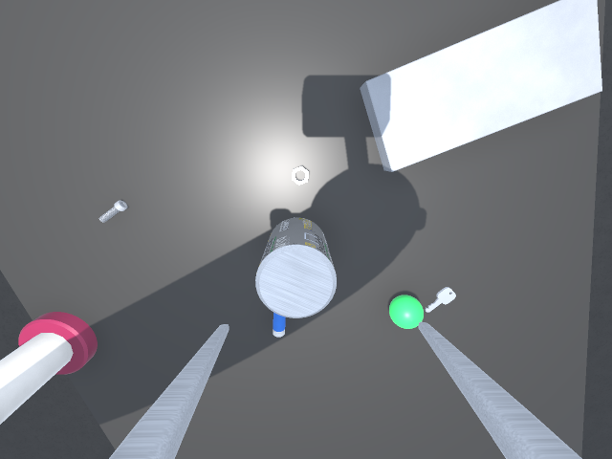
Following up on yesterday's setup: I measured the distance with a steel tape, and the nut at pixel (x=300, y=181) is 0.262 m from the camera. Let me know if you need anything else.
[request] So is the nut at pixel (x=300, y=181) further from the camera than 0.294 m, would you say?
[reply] no
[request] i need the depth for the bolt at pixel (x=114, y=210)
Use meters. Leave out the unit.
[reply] 0.267
